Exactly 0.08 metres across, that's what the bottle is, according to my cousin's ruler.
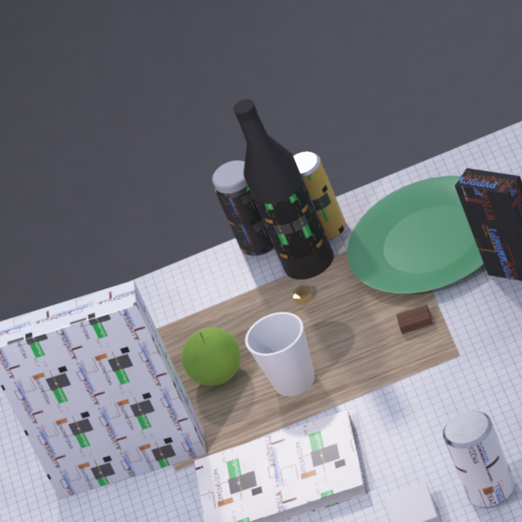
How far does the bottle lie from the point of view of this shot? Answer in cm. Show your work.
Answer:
Actual span ≈ 8.0 cm, as given
Opposite edges: (253, 198), (302, 177)
Apparent span = √((302 - 253)² + (198 - 177)²) = 53 px
Focal length ≈ 3500 px
Depth = focal length × actual span / apparent span = 3500 × 8.0 / 53 = 528.3 cm
